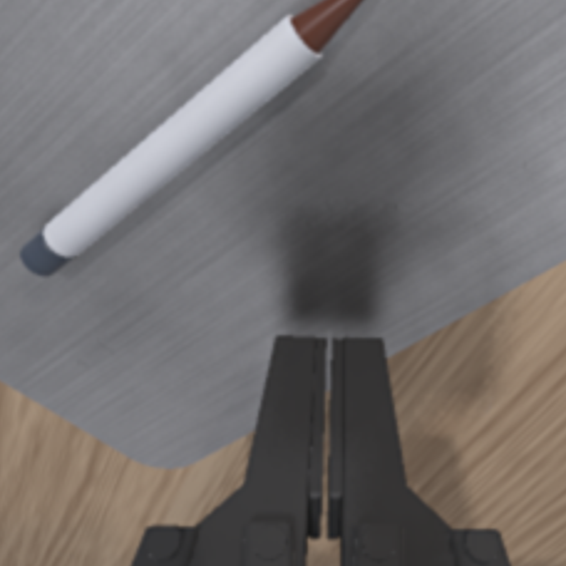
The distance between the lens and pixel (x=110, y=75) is 0.098 m.
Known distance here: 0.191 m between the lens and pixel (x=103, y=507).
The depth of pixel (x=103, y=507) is 0.191 m.
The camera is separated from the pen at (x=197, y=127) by 0.094 m.
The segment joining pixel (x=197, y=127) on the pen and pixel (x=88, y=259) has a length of 0.046 m.
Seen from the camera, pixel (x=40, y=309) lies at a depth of 0.137 m.
